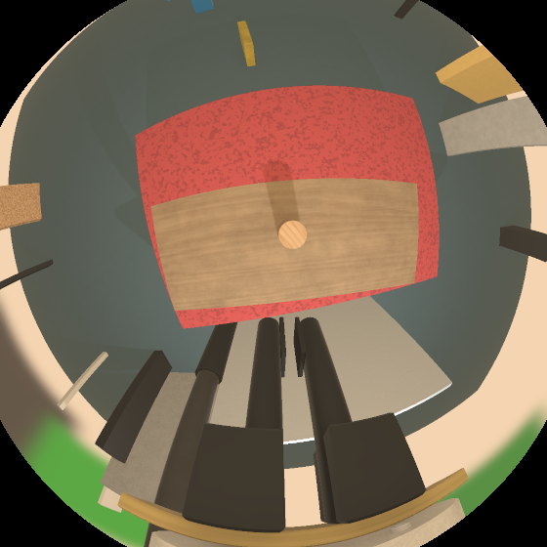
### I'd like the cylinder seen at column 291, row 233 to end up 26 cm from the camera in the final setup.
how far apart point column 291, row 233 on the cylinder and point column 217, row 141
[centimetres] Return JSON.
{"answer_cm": 27.3}

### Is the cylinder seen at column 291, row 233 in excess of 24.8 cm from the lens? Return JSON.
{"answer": true}

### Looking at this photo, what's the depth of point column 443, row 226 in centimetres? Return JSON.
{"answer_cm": 110.2}

